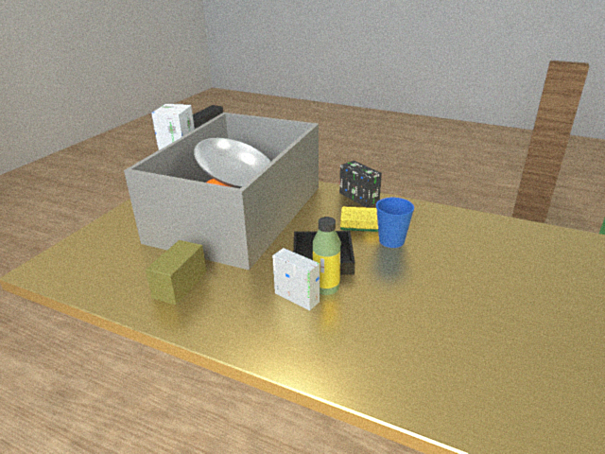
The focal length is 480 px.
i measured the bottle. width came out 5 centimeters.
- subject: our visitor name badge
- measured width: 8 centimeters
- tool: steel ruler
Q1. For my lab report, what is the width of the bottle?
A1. 5 centimeters wide.

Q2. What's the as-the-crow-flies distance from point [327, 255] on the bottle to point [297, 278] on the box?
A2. It comes to 7 centimeters.

